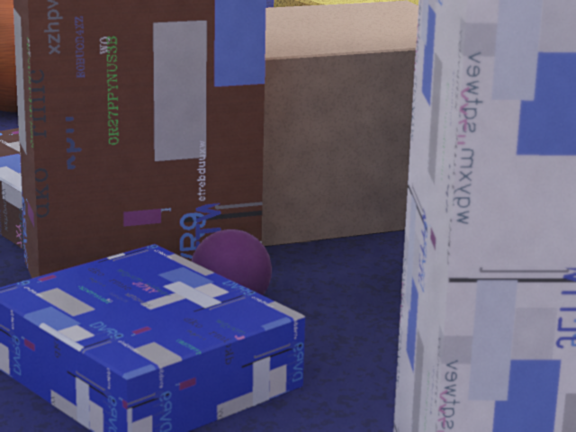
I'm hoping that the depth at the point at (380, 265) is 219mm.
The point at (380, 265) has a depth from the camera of 566mm.
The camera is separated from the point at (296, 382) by 458mm.
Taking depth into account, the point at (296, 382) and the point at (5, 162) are 202mm apart.
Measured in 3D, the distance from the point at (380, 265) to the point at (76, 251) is 126mm.
